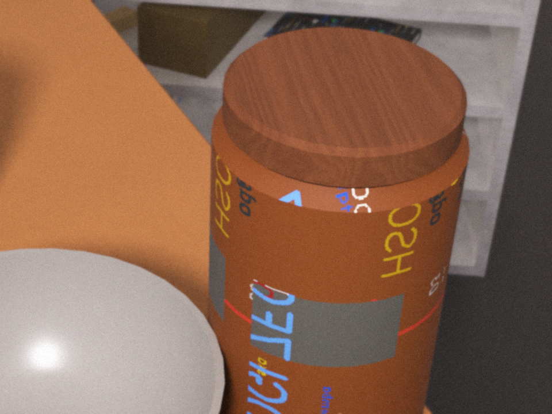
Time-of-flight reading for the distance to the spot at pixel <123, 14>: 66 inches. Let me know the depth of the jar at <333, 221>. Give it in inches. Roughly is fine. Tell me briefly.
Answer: Depth: 14 inches.
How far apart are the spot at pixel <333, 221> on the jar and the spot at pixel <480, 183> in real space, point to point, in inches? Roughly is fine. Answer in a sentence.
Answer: It comes to 52 inches.
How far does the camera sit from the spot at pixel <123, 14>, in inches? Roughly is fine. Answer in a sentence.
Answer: The camera is 66 inches from the spot at pixel <123, 14>.
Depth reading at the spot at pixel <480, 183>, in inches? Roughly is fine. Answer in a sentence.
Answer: The depth is 65 inches.
